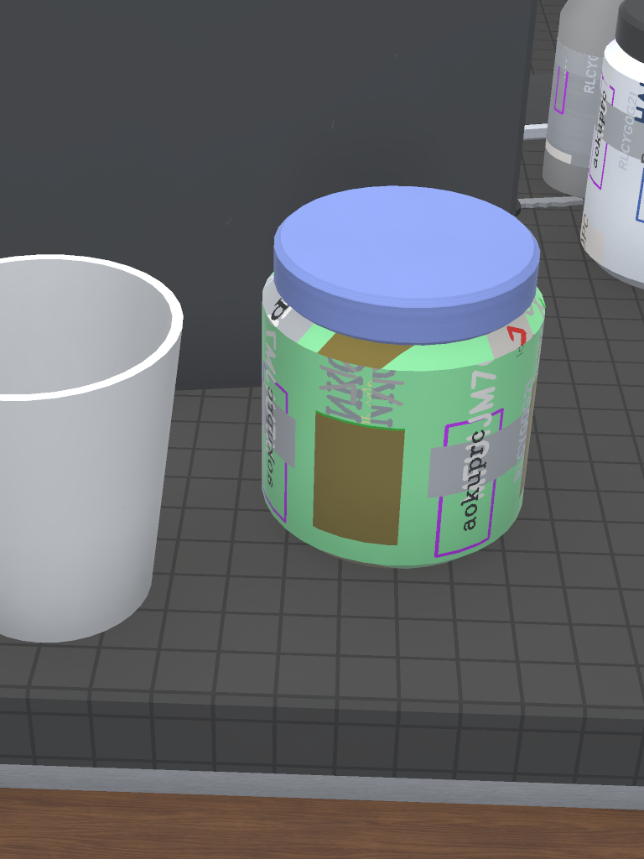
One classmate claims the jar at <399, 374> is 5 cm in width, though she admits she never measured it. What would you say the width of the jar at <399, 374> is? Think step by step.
Depth ≈ 44.1 cm
Opposite edges: (262, 377), (537, 377)
Span in pixels = 537 − 262 = 275 px
Focal length ≈ 1470 px
Physical span = depth × span in pixels ÷ focal length = 44.1 × 275 ÷ 1470 = 8.2 cm
